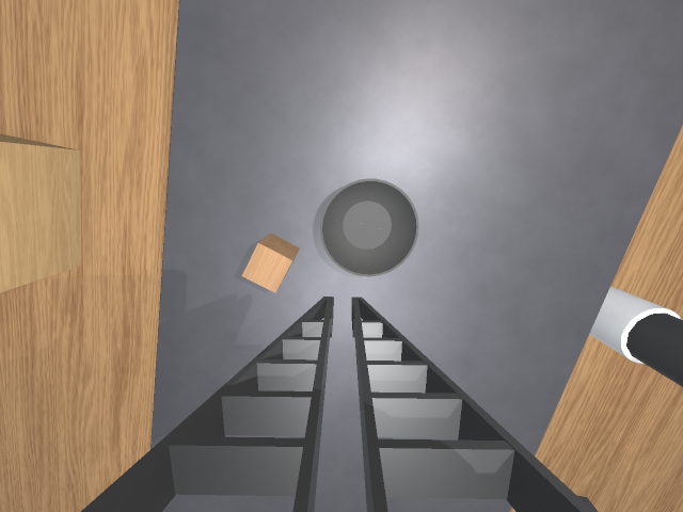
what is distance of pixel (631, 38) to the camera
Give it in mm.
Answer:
366 mm
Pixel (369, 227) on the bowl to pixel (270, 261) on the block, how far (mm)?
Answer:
143 mm
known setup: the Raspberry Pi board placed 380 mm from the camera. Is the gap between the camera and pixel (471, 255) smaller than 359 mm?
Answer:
nope
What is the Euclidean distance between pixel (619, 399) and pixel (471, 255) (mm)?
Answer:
1810 mm
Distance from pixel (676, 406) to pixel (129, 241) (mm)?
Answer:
2781 mm
